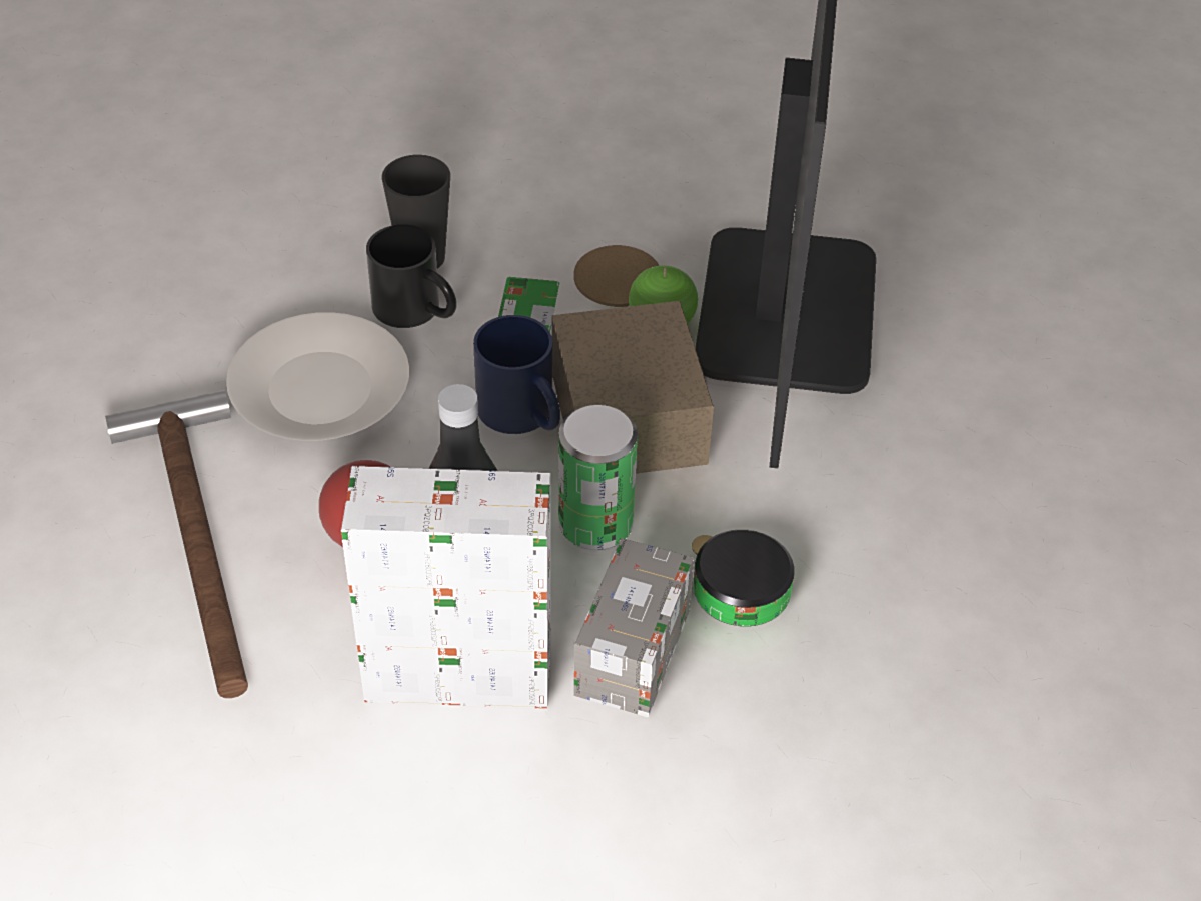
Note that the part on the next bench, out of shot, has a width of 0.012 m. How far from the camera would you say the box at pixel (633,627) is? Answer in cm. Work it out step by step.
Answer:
Actual span ≈ 7.8 cm
Endpoints: (590, 609), (676, 642)
Span in the image = √((676 - 590)² + (642 - 609)²) = 92 px
Focal length ≈ 1790 px
Distance from the camera = focal length × actual span / span in the image = 1790 × 7.8 / 92 = 151.8 cm
